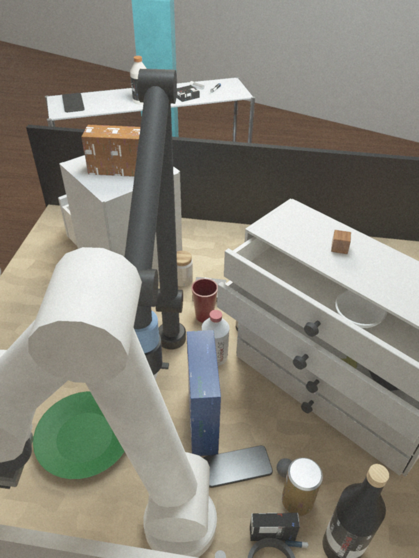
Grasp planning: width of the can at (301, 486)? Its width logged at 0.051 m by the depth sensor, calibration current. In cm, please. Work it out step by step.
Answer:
Physical size ≈ 5.1 cm (from the question)
Answer: 5.1 cm
